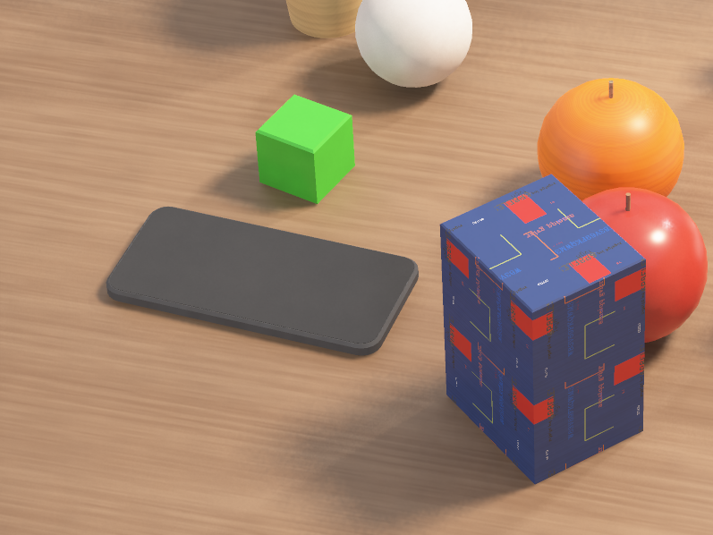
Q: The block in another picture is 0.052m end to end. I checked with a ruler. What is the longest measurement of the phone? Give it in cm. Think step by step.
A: Depth ≈ 167.2 cm
Opposite edges: (125, 250), (400, 310)
Size in the image = √((400 - 125)² + (310 - 250)²) = 281 px
Focal length ≈ 3150 px
Actual size = depth · size in the image / focal length = 167.2 · 281 / 3150 = 14.9 cm
